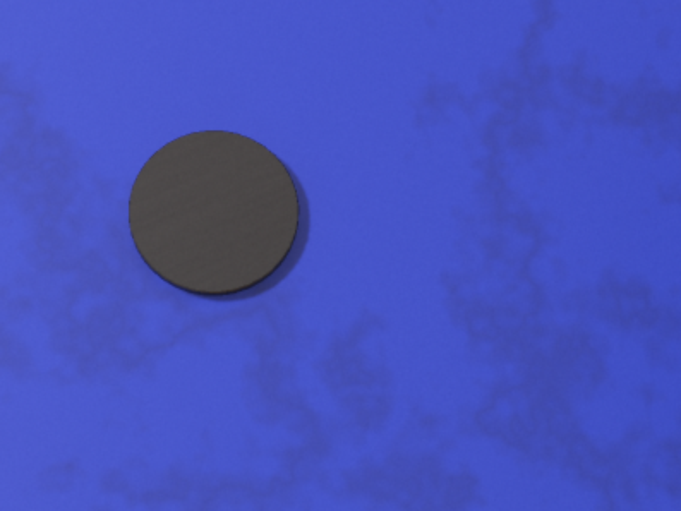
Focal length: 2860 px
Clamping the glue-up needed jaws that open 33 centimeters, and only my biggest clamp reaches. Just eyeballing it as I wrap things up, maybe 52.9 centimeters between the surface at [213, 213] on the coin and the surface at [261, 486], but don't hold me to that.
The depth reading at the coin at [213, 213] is 42.7 centimeters.
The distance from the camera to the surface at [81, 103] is 43.3 centimeters.
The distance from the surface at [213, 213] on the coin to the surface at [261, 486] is 4.2 centimeters.
